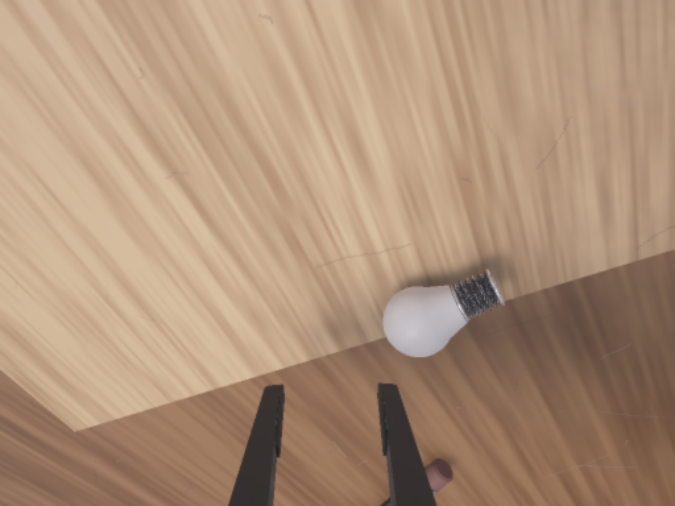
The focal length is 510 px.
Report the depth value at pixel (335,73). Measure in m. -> 0.12 m
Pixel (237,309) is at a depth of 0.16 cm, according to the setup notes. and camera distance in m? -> Roughly 0.16 m. The 0.16 cm figure must have the wrong number or unit.
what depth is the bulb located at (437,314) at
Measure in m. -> 0.15 m
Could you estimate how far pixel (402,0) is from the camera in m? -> 0.11 m
